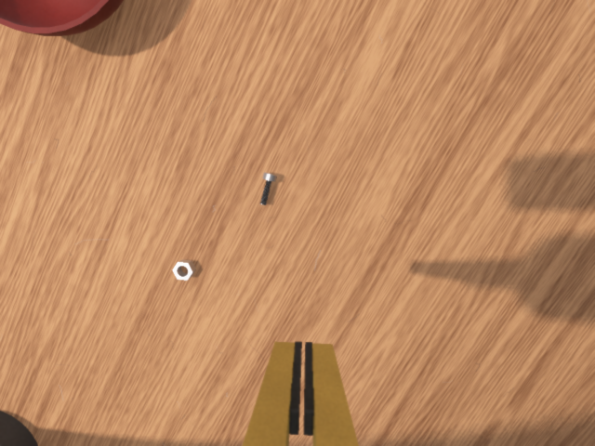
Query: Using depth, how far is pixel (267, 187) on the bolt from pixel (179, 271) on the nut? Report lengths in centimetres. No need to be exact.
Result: I get 9 cm.
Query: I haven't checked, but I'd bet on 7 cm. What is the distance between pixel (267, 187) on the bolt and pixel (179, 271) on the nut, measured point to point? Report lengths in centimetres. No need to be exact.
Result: Approximately 9 cm.
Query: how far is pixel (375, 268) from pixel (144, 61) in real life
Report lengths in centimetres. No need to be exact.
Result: ~21 cm
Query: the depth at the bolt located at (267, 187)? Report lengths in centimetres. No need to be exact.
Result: About 18 cm.
